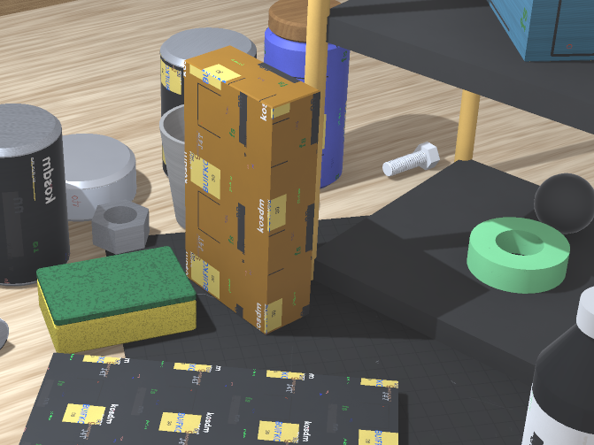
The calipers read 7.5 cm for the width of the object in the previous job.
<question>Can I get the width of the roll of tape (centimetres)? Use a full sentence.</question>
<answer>The roll of tape has a width of 6.4 cm.</answer>
